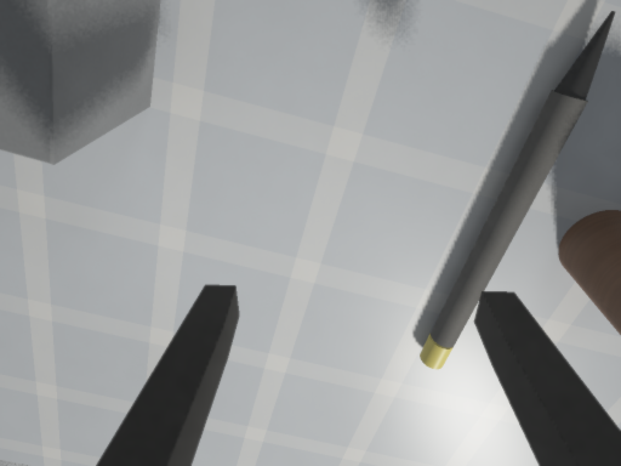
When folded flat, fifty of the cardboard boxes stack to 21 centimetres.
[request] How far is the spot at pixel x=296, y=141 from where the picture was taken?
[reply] It's roughly 15.1 centimetres from the lens.
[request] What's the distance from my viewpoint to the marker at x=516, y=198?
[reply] The marker at x=516, y=198 sits about 14.6 centimetres away.
